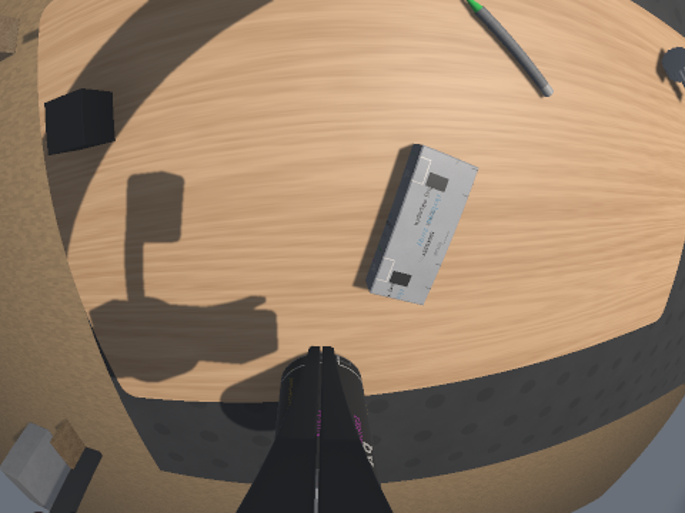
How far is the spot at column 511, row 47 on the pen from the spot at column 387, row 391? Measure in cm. 28.5
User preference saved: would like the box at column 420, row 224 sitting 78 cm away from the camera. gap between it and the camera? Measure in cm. 18.7
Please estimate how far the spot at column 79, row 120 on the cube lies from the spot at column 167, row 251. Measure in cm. 10.9
